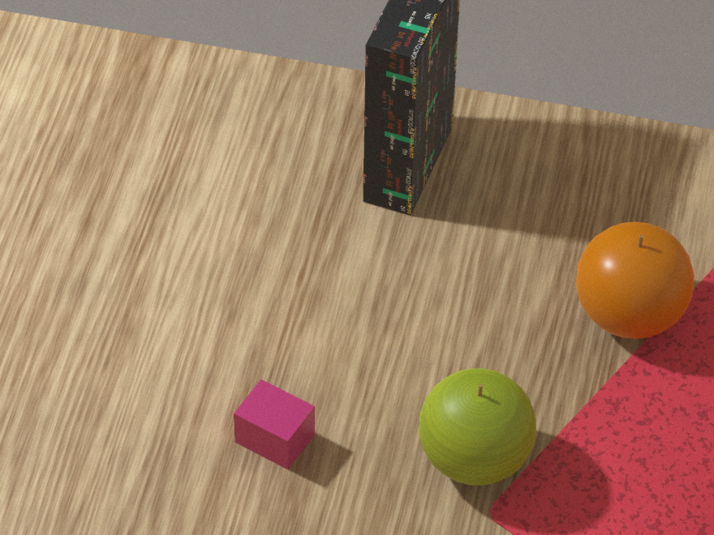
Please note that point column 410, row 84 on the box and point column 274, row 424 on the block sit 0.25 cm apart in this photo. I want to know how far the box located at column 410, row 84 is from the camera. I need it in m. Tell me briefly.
It's roughly 1.79 metres from the lens.
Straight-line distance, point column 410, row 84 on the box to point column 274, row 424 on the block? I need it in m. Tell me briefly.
I think there's been a mix-up: it looks like 0.25 metres, not 0.25 cm.
